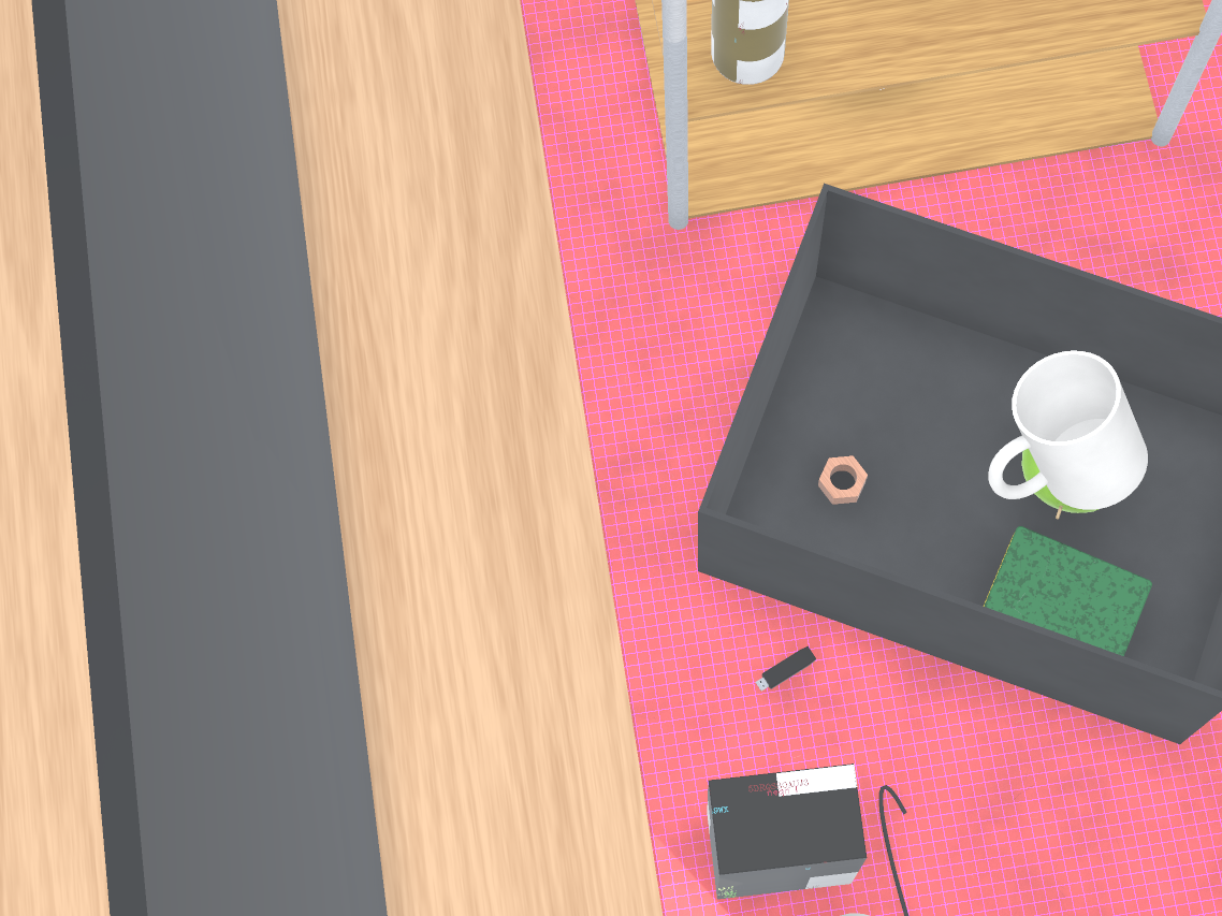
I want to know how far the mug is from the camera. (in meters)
1.63

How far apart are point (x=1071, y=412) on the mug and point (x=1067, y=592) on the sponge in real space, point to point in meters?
0.14

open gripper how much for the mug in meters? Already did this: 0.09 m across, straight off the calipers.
0.09

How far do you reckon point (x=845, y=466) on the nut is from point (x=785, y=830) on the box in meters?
0.34

